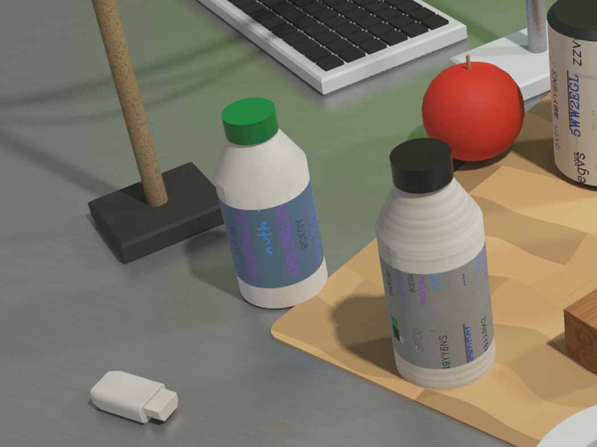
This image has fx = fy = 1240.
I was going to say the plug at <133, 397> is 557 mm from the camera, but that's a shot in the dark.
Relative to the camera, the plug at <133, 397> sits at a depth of 666 mm.
